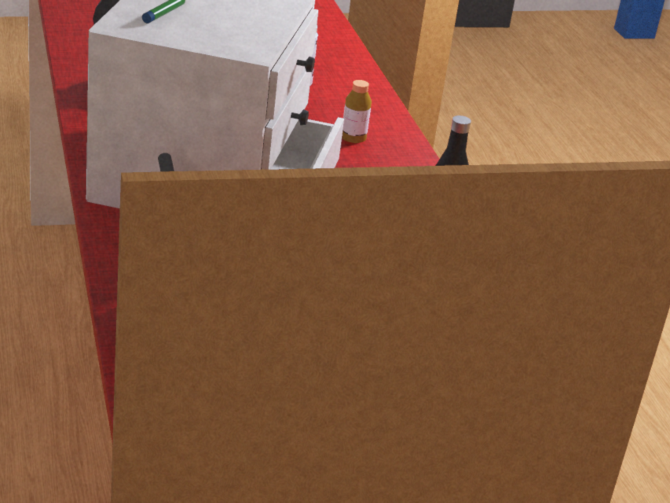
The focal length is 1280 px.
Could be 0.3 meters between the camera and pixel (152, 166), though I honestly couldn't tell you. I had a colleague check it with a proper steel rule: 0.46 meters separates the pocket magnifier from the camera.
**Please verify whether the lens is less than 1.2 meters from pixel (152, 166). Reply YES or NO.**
NO

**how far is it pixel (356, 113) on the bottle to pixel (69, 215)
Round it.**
approximately 1.4 meters

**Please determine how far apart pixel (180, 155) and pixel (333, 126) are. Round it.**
approximately 0.4 meters

